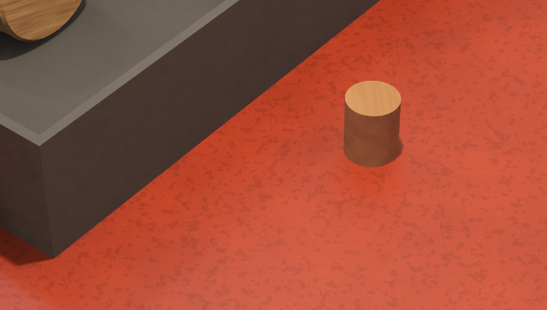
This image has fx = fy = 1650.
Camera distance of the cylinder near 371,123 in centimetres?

86cm

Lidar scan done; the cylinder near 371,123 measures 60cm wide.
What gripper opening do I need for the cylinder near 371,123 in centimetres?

It looks closer to 2.9cm, so I'd double-check that 60cm.

